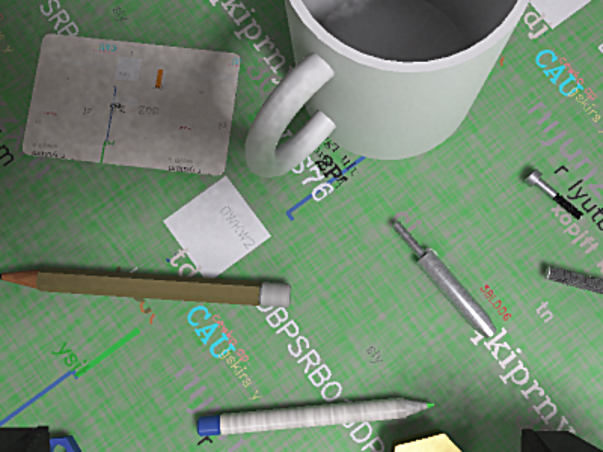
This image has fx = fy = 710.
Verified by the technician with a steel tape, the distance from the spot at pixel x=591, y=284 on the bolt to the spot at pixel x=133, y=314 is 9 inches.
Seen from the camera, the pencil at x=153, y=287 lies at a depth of 14 inches.
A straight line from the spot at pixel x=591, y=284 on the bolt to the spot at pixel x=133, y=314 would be 9 inches long.
